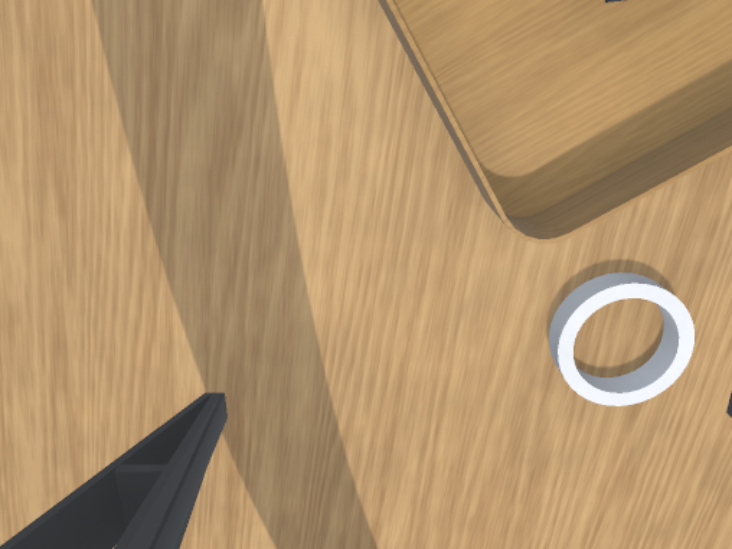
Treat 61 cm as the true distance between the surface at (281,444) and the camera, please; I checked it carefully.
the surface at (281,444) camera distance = 61 cm
